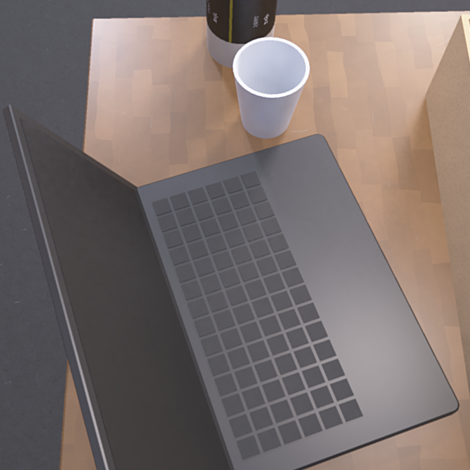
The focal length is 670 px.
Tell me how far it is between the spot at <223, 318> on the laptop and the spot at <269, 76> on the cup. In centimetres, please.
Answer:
Somewhere around 26.7 centimeters.
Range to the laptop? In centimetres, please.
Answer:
61.9 centimeters, roughly.
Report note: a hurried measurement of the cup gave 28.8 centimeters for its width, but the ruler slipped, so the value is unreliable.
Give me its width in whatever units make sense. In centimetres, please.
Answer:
Roughly 7.1 centimeters.
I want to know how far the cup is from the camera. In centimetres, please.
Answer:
Approximately 71 centimeters.
